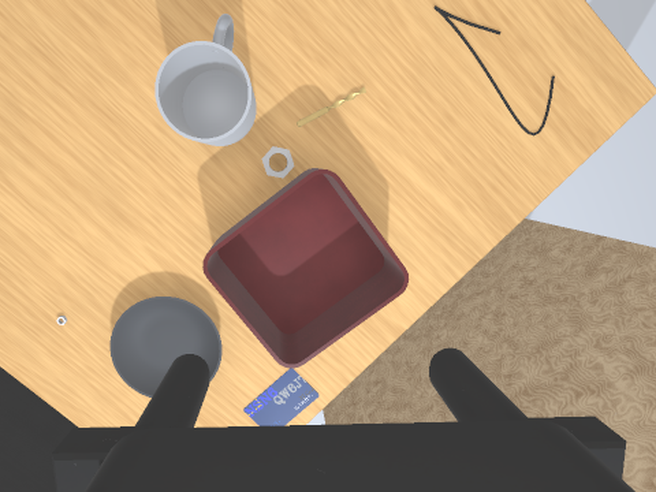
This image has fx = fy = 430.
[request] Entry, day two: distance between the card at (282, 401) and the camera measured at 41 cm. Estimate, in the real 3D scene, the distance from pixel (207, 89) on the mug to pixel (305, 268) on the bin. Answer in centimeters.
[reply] 17.3
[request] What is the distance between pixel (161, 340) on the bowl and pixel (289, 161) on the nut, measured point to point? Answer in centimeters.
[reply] 19.8
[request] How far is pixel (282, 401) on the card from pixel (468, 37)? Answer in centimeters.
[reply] 35.9
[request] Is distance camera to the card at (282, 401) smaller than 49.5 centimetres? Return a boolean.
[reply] true
